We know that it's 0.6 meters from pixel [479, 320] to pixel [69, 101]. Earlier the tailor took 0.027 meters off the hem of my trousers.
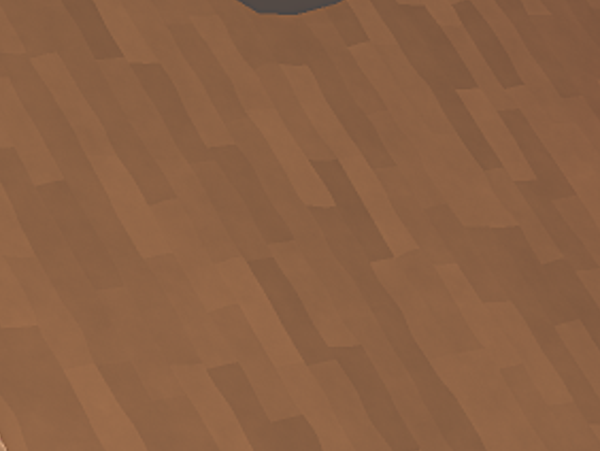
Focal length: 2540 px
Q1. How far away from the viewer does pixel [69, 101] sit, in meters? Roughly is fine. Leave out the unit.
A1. 3.2

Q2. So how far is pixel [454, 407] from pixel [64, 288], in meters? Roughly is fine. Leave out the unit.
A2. 0.5

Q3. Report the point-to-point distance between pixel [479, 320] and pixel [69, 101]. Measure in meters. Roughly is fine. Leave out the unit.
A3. 0.6

